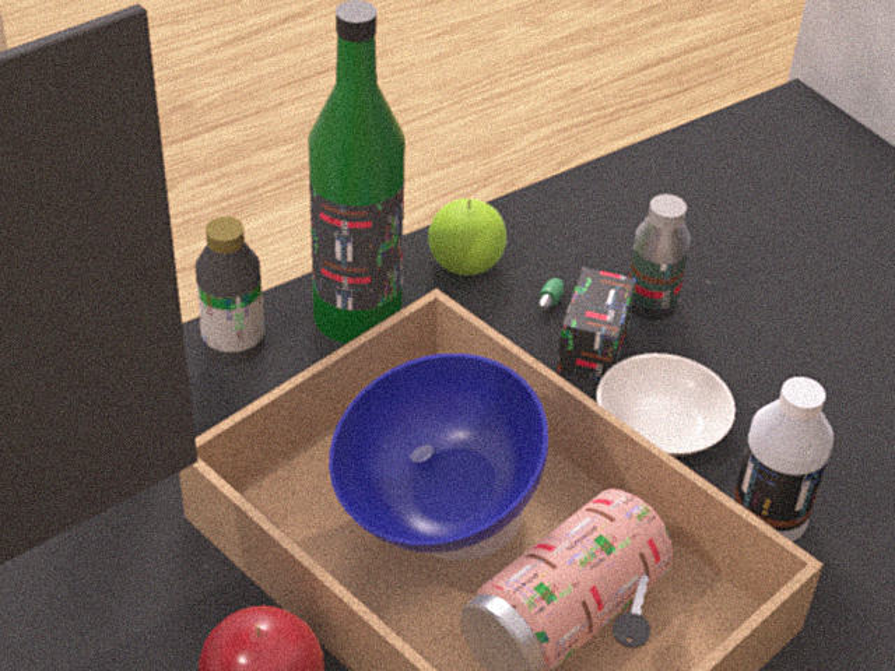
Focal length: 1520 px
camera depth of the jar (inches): 40.2
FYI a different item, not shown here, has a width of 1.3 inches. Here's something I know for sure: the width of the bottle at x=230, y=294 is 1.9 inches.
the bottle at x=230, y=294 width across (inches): 1.9
